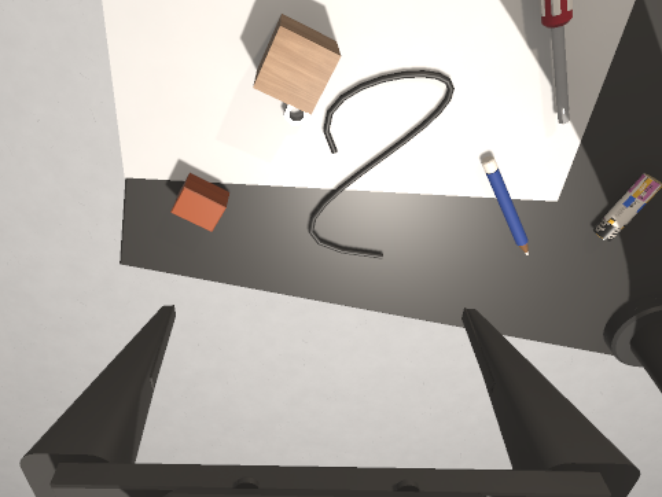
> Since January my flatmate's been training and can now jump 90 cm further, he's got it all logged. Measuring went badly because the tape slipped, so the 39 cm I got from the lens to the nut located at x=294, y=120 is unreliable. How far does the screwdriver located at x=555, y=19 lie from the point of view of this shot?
38.2 cm
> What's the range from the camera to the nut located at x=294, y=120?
42.3 cm
